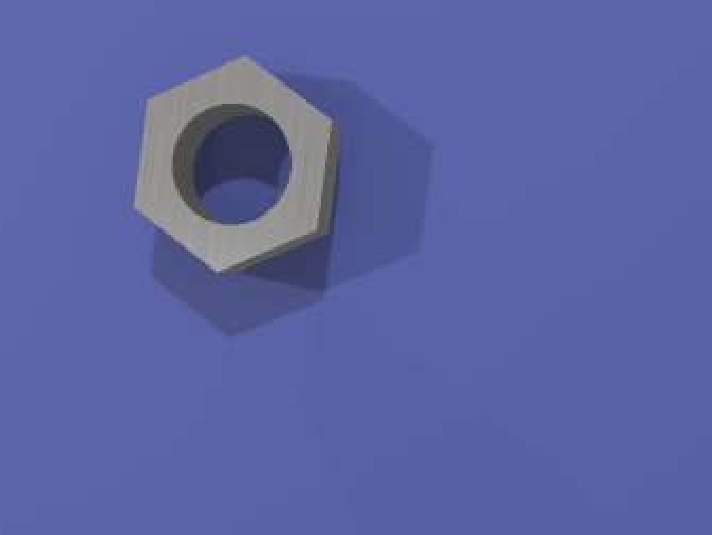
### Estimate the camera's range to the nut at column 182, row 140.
Approximately 7.4 in.

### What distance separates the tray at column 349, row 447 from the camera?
Approximately 7.7 in.

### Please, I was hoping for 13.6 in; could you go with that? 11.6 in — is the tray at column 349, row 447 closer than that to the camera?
Yes.

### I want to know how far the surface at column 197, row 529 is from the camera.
Approximately 7.8 in.

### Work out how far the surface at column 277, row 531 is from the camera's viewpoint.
Approximately 7.8 in.

